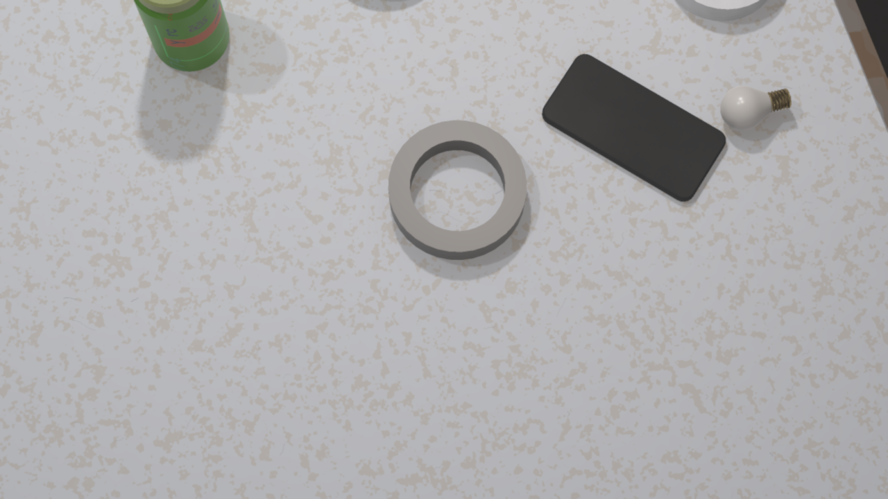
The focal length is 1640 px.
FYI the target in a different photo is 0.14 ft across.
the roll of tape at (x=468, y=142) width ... 0.4 ft
